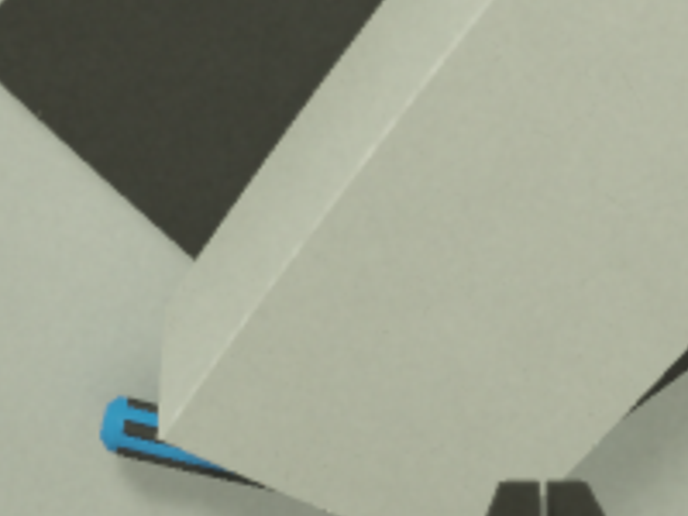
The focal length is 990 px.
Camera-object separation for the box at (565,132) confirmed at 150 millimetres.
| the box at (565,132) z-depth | 150 millimetres |
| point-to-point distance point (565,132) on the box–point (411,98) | 25 millimetres |
